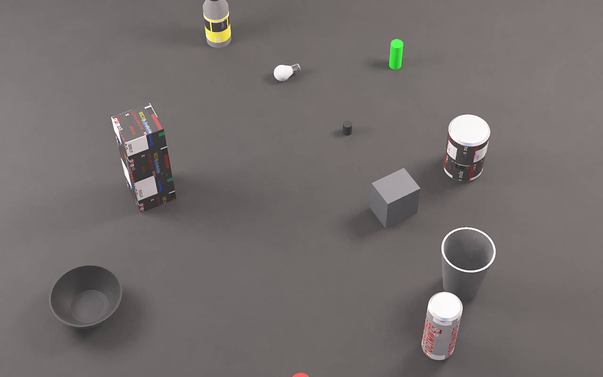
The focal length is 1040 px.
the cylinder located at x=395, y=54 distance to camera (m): 2.1
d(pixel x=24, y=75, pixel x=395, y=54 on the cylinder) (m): 0.7
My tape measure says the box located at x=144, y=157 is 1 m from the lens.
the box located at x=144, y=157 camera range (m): 1
